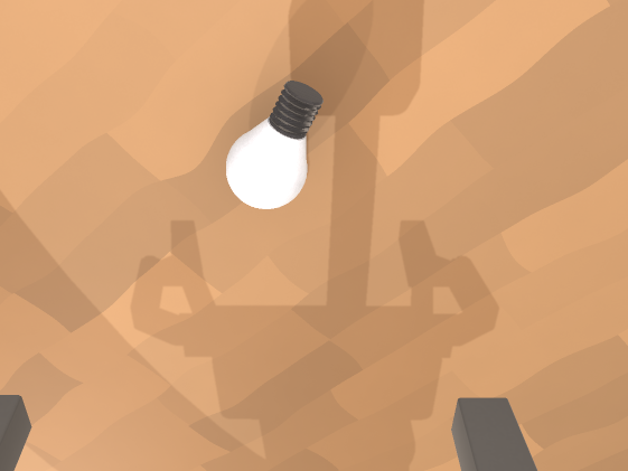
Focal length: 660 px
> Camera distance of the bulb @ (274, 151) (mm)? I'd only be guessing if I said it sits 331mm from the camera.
256
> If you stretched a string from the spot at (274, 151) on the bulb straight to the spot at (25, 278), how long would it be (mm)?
157
